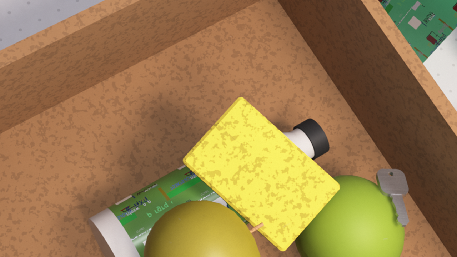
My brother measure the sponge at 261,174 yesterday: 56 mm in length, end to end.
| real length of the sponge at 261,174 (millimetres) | 56 |
